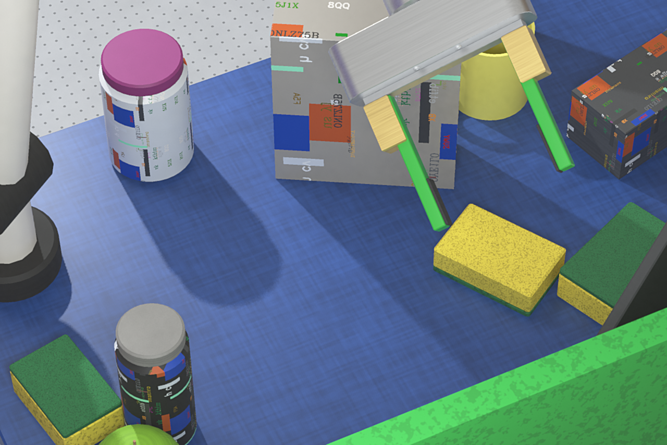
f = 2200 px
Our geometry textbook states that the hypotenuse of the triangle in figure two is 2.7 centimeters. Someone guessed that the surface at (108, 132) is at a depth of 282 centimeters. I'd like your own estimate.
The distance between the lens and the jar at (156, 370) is 177 centimeters.
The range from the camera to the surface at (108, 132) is 203 centimeters.
